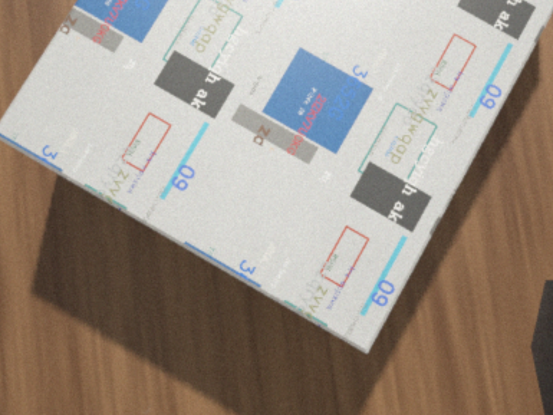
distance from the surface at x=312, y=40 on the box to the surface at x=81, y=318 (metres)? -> They're about 0.112 m apart.
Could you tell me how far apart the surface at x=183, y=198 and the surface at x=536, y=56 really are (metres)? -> Estimated: 0.131 m.
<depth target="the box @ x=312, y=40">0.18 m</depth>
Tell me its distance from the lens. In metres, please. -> The depth is 0.18 m.
